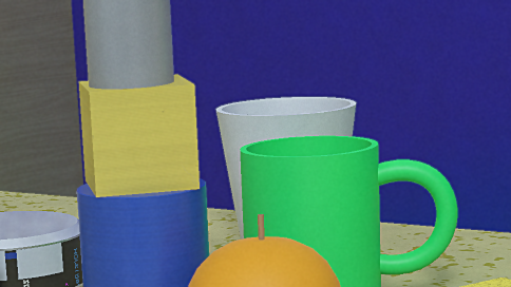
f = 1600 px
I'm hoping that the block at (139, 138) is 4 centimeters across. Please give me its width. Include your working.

Depth ≈ 67.1 cm
Edge pixels: (82, 139), (195, 132)
Apparent size = √((195 − 82)² + (139 − 132)²) = 113 px
Actual size = depth × apparent size ÷ focal length = 67.1 × 113 ÷ 1600 = 4.7 cm
